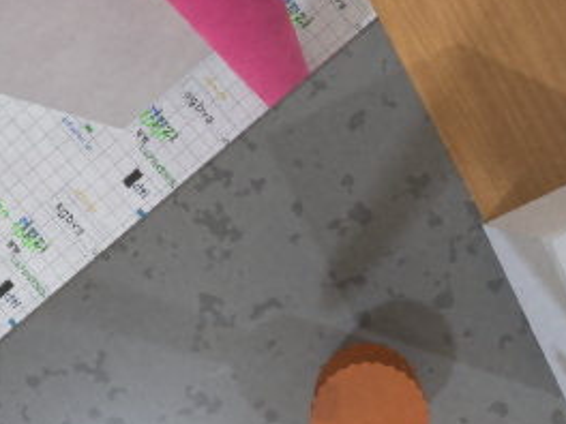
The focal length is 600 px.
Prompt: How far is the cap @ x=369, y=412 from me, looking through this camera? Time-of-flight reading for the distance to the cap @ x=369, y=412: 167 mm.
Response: 167 mm

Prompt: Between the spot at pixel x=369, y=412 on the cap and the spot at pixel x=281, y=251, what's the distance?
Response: 56 mm

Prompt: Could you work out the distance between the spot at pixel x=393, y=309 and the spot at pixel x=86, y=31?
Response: 647 mm

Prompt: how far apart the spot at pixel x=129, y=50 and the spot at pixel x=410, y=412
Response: 771 mm

